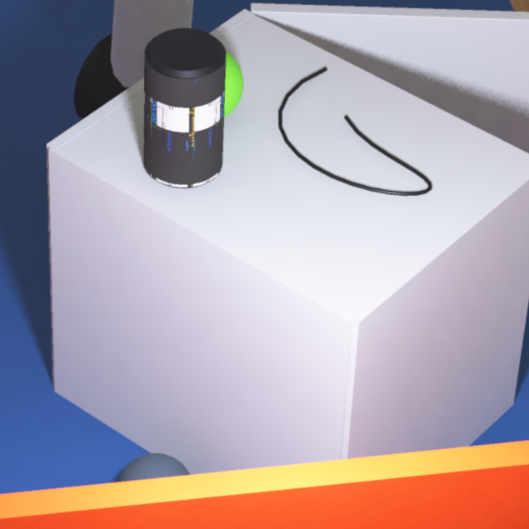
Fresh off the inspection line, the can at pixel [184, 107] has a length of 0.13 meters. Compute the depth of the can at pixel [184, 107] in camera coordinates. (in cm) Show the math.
True span ≈ 13.0 cm (given)
Opposite edges: (184, 187), (185, 28)
Span in the image = √((185 - 184)² + (187 - 28)²) = 159 px
Focal length ≈ 2420 px
Distance = focal length · true span / span in the image = 2420 · 13.0 / 159 = 197.9 cm
